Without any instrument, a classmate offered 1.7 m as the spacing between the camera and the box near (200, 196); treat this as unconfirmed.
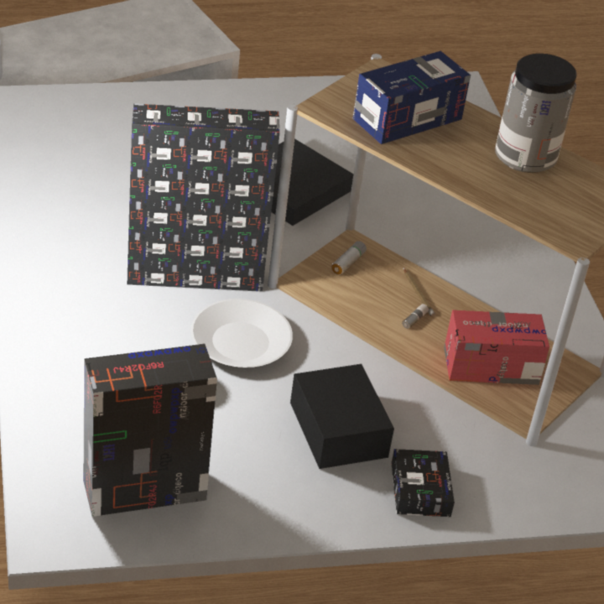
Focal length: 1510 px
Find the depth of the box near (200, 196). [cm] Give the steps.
Actual span ~ 20.3 cm
Endpoints: (130, 194), (272, 201)
Span in pixels = sqrt((272 - 130)**2 + (201 - 194)**2) = 142 px
Depth = focal length * actual span / span in pixels = 1510 * 20.3 / 142 = 215.9 cm
